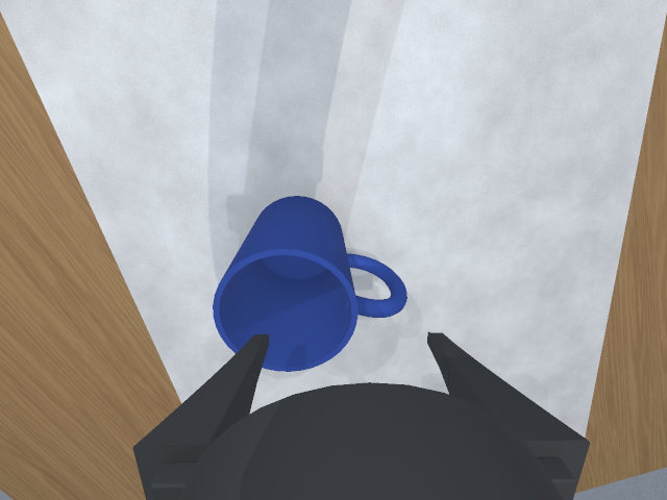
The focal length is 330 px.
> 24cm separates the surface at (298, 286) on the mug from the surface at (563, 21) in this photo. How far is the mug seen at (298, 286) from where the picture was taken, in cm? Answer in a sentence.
Seen from the camera, the mug seen at (298, 286) lies at a depth of 24.4cm.
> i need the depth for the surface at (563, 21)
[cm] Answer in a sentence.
Relative to the camera, the surface at (563, 21) sits at a depth of 20cm.
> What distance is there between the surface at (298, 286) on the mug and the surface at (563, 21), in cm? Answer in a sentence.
The distance from the surface at (298, 286) on the mug to the surface at (563, 21) is 24cm.
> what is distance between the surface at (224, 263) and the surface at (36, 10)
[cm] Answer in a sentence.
The segment joining the surface at (224, 263) and the surface at (36, 10) has a length of 18.2cm.
